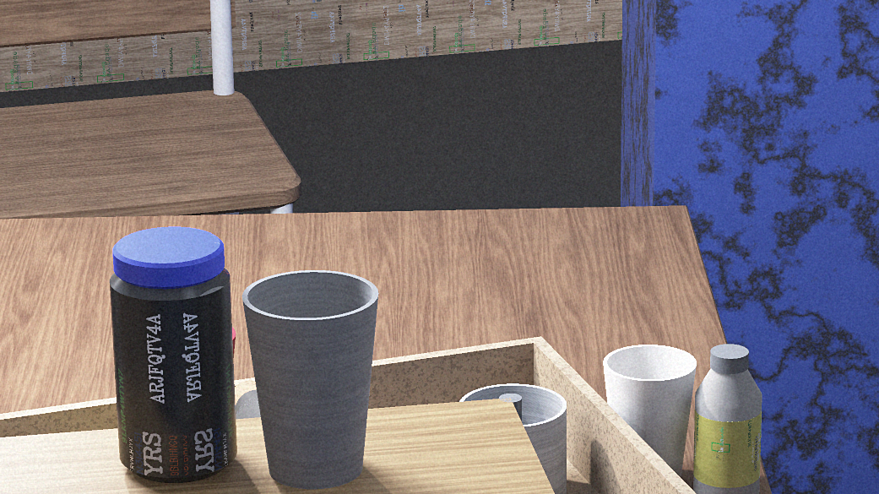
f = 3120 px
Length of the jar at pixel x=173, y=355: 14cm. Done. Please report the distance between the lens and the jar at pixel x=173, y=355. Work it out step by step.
Real span ~ 14.0 cm (as stated)
Edge pixels: (167, 227), (178, 482)
Span in the image = sqrt((178 - 167)**2 + (482 - 227)**2) = 255 px
Depth = focal length * real span / span in the image = 3120 * 14.0 / 255 = 171.3 cm
